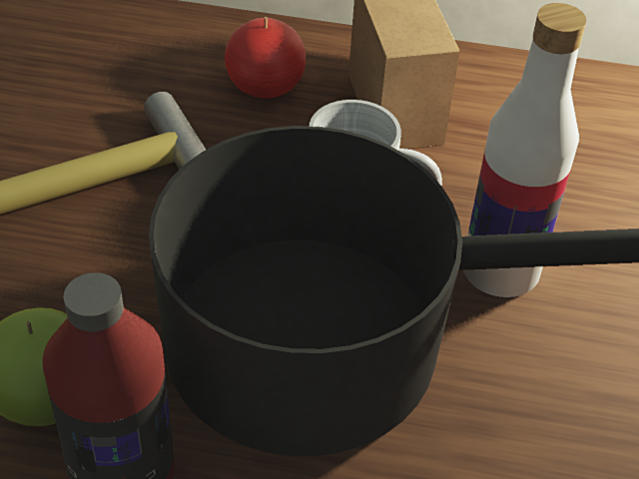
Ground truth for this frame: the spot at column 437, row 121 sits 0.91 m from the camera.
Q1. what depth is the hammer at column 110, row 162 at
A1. 0.867 m

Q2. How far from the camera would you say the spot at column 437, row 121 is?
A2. 0.91 m

